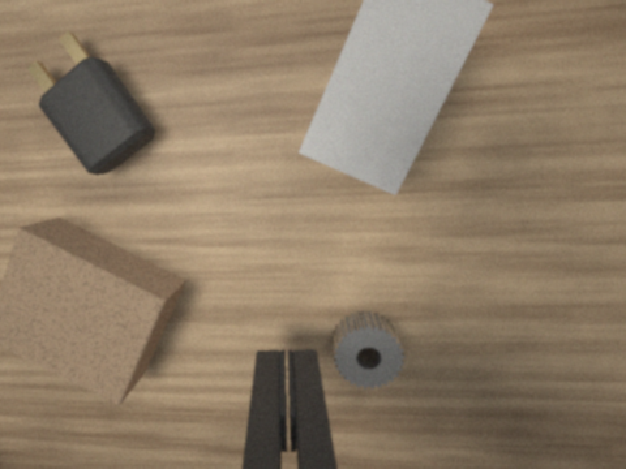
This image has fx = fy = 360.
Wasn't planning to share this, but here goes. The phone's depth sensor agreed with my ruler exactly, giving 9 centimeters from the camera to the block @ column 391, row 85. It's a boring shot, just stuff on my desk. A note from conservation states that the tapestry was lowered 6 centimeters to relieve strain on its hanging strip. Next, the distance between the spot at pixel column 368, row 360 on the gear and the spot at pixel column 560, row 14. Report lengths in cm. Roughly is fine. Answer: approximately 13 centimeters
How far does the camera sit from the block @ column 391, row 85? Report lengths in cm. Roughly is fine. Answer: 9 centimeters
